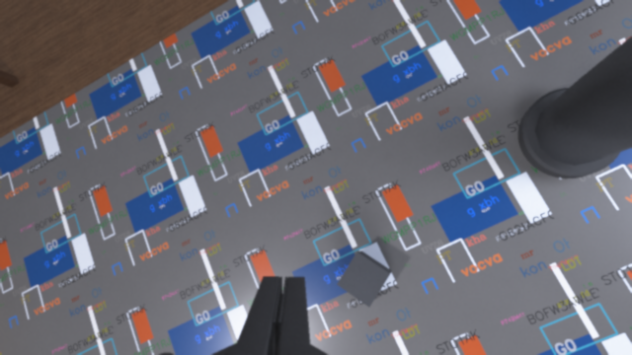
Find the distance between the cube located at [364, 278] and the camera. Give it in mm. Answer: 383mm
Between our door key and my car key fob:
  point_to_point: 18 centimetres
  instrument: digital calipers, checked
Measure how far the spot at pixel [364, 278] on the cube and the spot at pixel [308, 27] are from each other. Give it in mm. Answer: 309mm
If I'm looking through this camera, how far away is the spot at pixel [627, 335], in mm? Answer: 359mm
